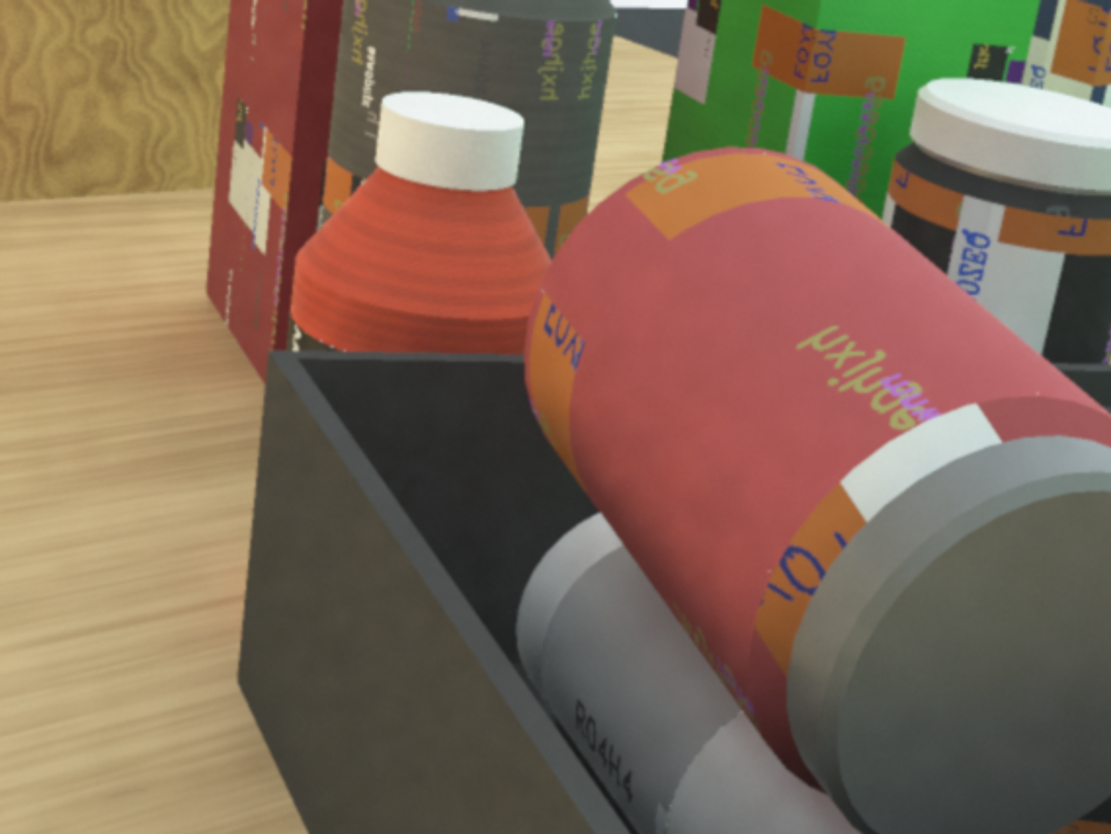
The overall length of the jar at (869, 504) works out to 5.5 inches.
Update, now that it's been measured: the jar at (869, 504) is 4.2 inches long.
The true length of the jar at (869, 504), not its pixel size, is 4.2 inches.
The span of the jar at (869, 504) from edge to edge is 2.2 inches.
